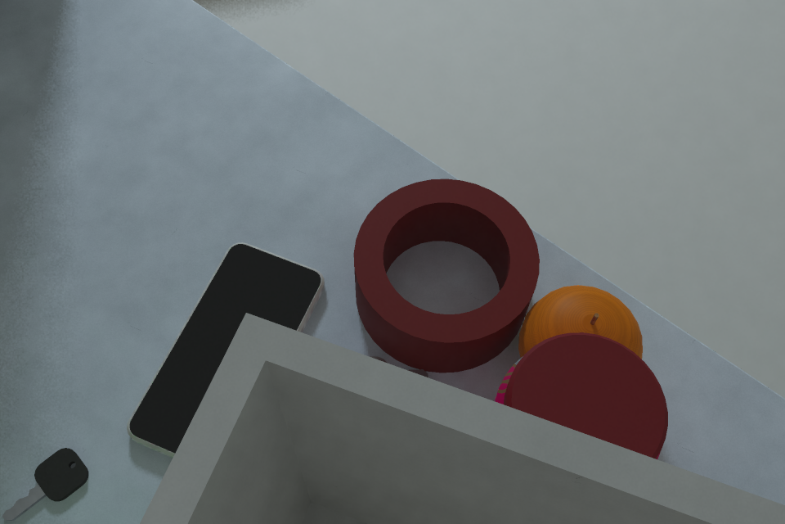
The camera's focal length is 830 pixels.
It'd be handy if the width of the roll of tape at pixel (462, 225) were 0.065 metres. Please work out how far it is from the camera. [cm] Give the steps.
Real size ≈ 10.8 cm
Opposite edges: (355, 275), (538, 275)
Size in the image = 538 − 355 = 183 px
Depth = focal length × real size ÷ size in the image = 830 × 10.8 ÷ 183 = 49.0 cm
